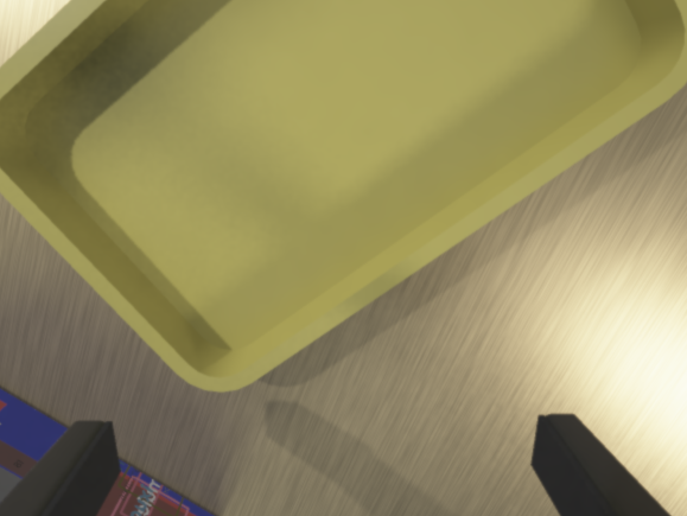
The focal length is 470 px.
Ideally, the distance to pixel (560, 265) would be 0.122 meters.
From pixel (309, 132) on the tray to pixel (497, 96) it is 0.037 meters.
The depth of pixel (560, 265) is 0.107 meters.
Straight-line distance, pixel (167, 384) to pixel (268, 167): 0.059 meters.
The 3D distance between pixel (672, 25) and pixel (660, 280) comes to 0.055 meters.
